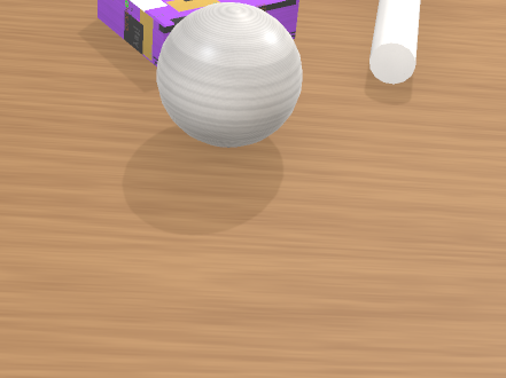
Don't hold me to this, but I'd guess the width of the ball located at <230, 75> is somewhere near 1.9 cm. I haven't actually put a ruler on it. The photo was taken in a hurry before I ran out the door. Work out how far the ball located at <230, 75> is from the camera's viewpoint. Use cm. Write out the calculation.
True span ~ 6.4 cm
Edges: (178, 23), (280, 125)
Span in the image = sqrt((280 - 178)**2 + (125 - 23)**2) = 144 px
Focal length ~ 990 px
Distance = focal length * true span / span in the image = 990 * 6.4 / 144 = 44.0 cm
